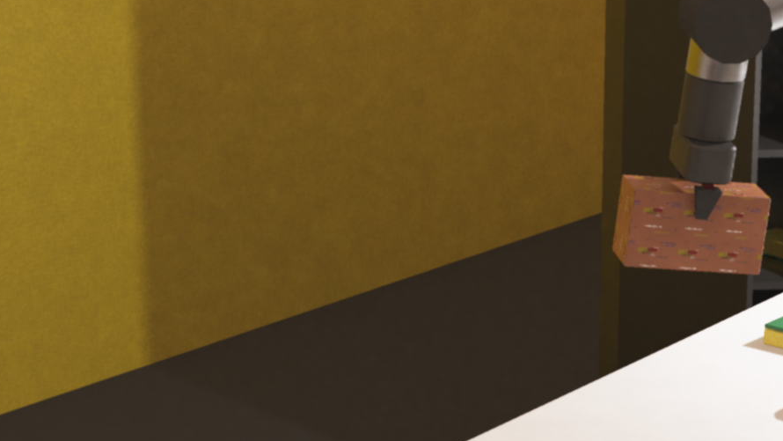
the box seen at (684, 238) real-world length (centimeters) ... 18
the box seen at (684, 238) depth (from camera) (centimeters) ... 272
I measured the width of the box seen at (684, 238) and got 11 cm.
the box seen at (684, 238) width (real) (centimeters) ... 11
